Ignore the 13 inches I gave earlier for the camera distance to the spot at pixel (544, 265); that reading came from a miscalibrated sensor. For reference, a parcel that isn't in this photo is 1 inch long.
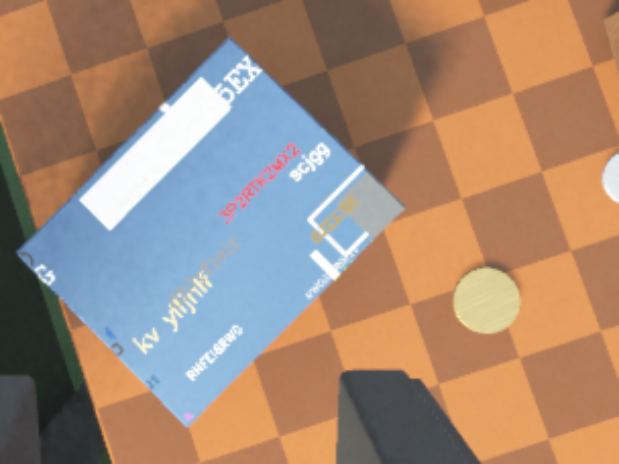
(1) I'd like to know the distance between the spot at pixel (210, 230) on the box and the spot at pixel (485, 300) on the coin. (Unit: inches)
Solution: 4.6
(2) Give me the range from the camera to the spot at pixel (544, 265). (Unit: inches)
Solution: 10.7
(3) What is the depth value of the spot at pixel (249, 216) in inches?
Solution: 8.2
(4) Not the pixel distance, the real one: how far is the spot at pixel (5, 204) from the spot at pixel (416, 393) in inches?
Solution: 42.7
